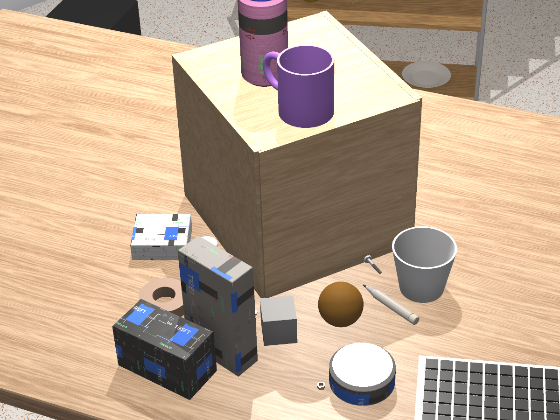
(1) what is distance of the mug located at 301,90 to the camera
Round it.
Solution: about 5 feet
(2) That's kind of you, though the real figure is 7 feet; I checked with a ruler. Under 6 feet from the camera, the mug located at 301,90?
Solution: no
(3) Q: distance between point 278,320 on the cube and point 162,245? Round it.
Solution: about 1 foot
